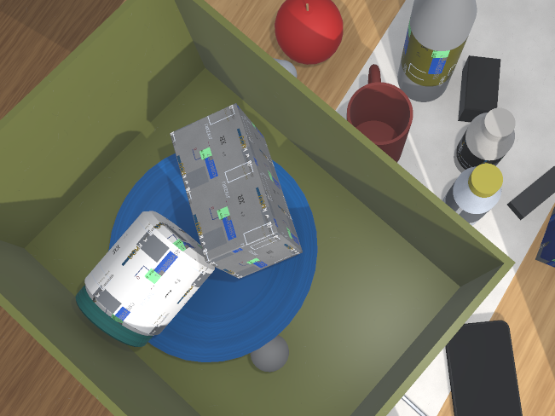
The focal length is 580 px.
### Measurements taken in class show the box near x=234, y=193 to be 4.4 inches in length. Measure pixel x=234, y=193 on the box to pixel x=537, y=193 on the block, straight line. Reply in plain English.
9.8 inches

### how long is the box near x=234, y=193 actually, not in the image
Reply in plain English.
No need to estimate: it's 4.4 inches.

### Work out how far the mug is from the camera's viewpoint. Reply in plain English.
18.5 inches.

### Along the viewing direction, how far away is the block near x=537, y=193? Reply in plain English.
18.5 inches from the camera.

